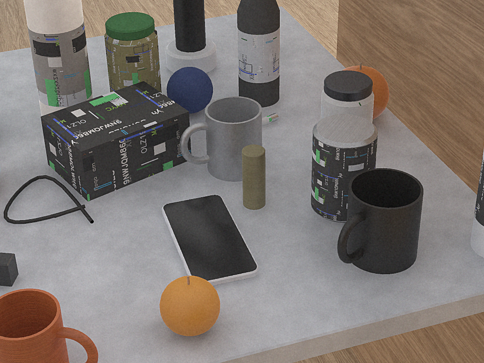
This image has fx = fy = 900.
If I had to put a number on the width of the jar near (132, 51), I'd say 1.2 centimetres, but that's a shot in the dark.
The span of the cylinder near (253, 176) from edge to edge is 2.7 centimetres.
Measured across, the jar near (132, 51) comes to 7.4 centimetres.
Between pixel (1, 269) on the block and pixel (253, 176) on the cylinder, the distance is 30.8 centimetres.
